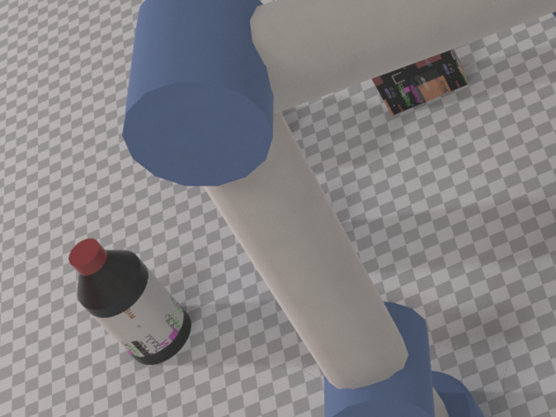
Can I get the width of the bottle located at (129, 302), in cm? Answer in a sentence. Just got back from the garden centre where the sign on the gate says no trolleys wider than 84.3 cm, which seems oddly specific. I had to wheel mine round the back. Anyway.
The physical width of the bottle located at (129, 302) comes out to 6.1 cm.
